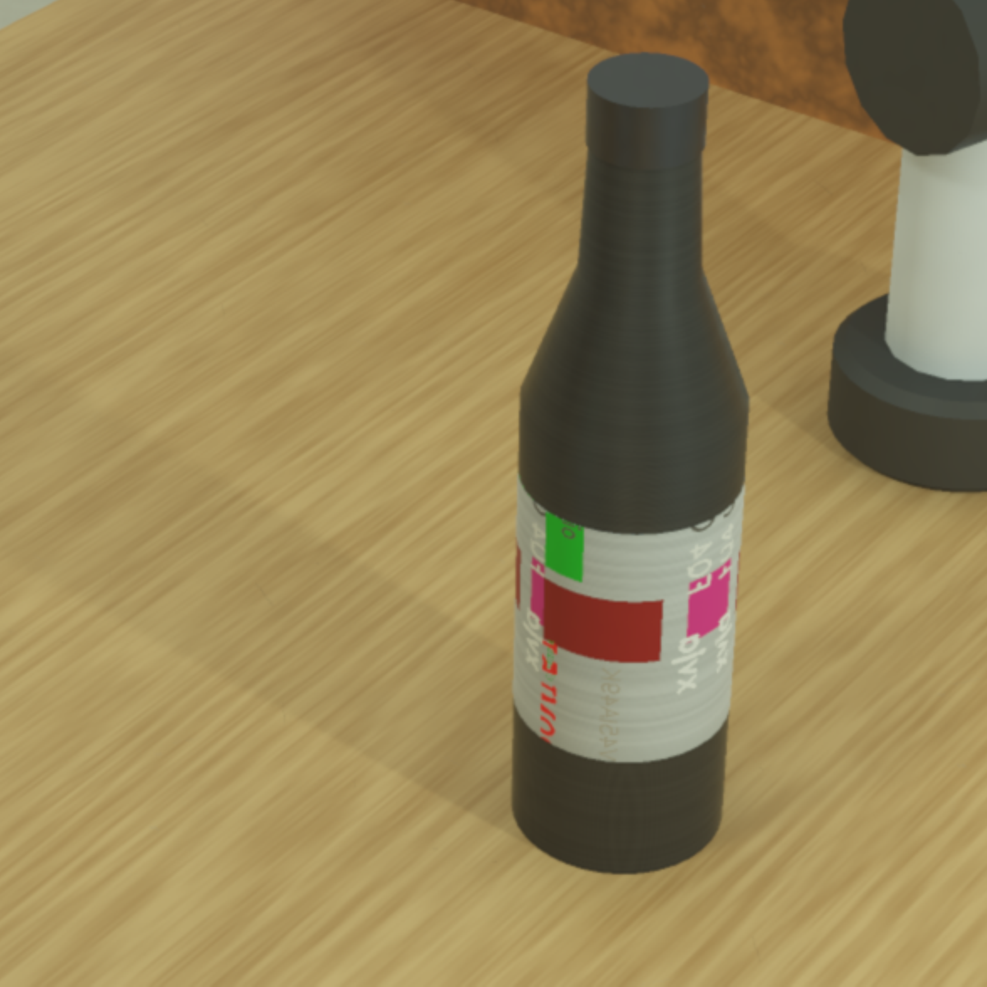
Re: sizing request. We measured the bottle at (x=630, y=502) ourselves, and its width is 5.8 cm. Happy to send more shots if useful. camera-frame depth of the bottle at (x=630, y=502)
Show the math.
Actual size ≈ 5.8 cm (given)
Opposite edges: (519, 457), (744, 469)
Size in the image = √((744 − 519)² + (469 − 457)²) = 225 px
Focal length ≈ 3210 px
Depth = focal length × actual size ÷ size in the image = 3210 × 5.8 ÷ 225 = 82.7 cm
